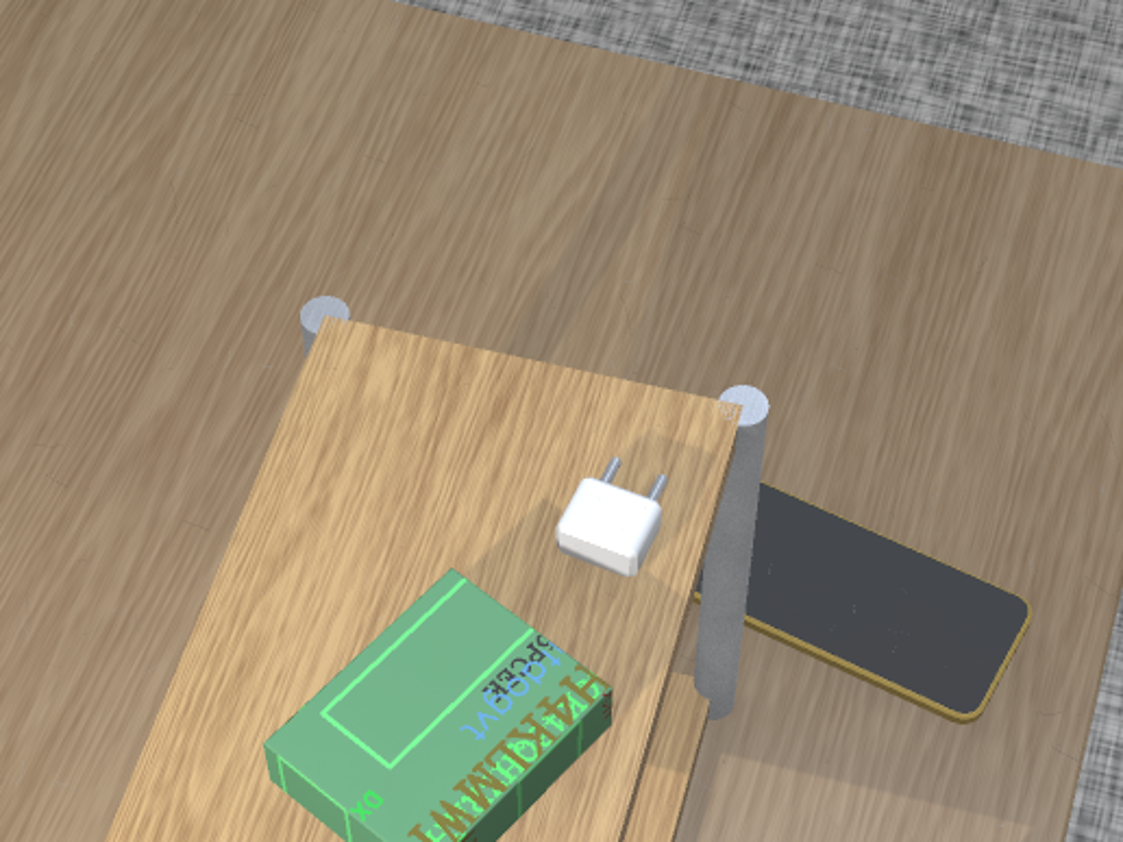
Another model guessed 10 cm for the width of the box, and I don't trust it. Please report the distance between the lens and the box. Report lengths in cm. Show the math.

Physical size ≈ 9.9 cm
Edges: (338, 834), (537, 633)
Apparent size = √((537 - 338)² + (834 - 633)²) = 283 px
Focal length ≈ 2480 px
Distance = focal length · physical size / apparent size = 2480 · 9.9 / 283 = 86.8 cm
